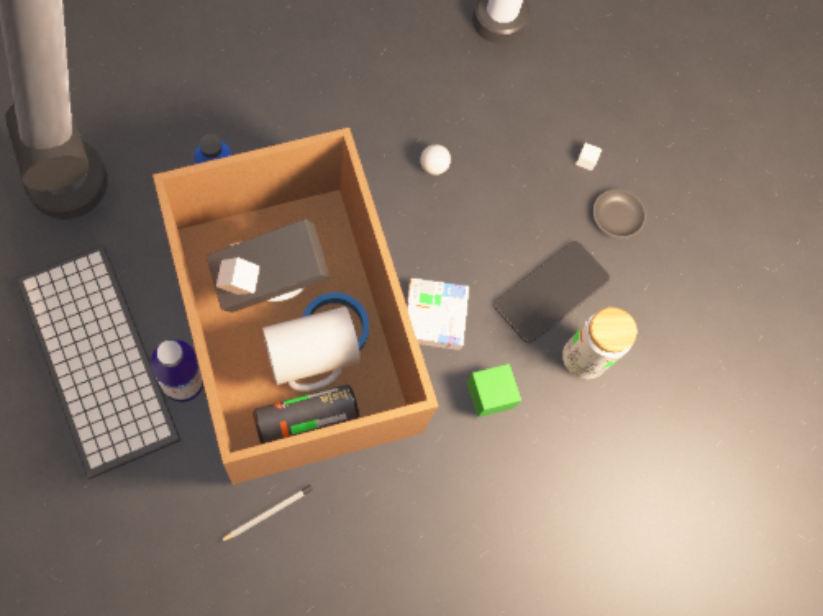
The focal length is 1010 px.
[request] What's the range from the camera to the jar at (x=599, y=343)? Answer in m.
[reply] 1.25
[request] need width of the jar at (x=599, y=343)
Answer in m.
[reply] 0.06
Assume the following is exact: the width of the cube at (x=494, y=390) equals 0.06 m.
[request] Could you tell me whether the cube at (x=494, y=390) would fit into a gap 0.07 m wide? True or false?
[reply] True.
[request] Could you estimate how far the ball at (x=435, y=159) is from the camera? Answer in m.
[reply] 1.46
